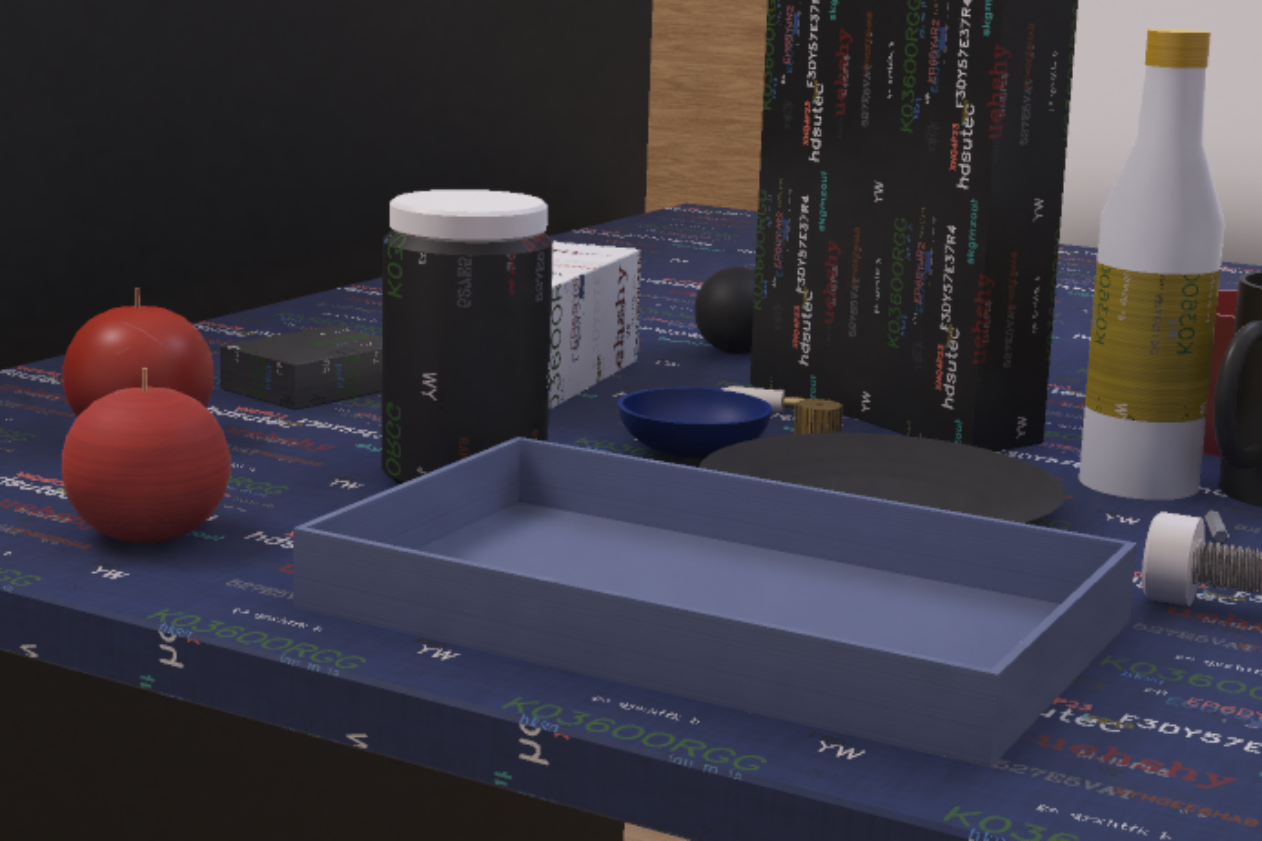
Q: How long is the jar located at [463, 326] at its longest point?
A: 13.2 cm
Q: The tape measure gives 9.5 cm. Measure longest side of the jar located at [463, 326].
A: 9.5 cm
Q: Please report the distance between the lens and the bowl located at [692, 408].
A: 83.9 cm
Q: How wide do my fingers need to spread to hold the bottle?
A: 4.1 cm
